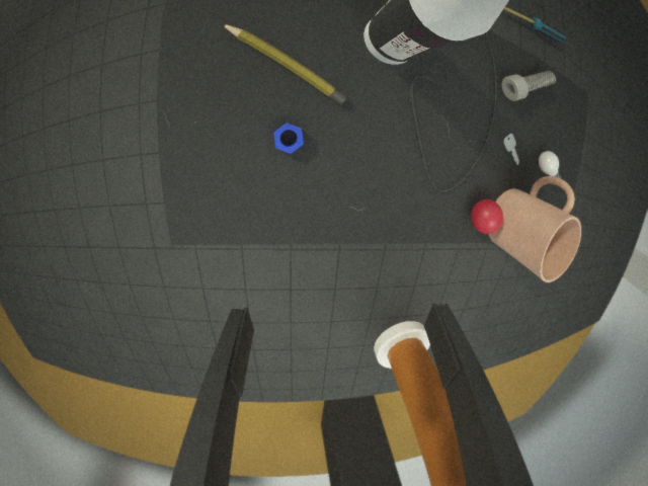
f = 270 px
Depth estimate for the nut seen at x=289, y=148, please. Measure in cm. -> 23.4
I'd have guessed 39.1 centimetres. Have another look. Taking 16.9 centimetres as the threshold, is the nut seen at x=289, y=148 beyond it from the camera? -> Yes
